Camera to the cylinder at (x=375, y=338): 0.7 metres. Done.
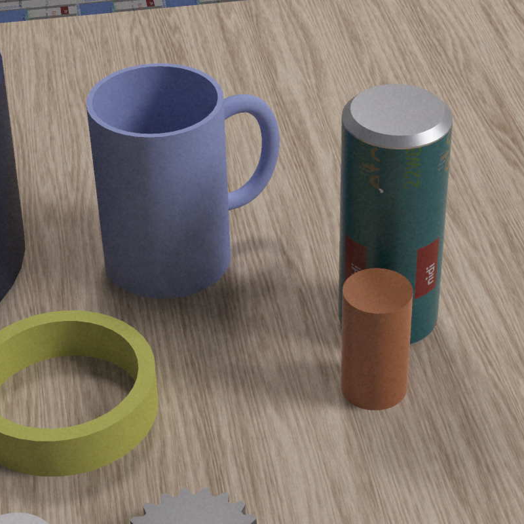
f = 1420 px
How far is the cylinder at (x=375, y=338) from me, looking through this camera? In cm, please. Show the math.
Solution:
Distance from the camera = 70.0 cm (given)
Answer: 70.0 cm
